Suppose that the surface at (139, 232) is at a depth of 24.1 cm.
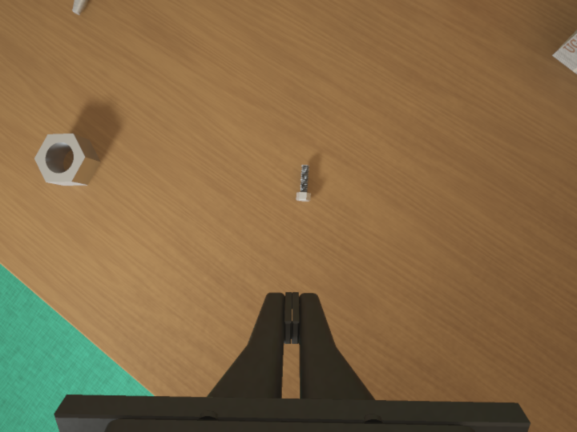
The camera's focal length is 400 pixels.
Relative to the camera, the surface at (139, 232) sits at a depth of 24.1 cm.
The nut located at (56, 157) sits 24.5 cm from the camera.
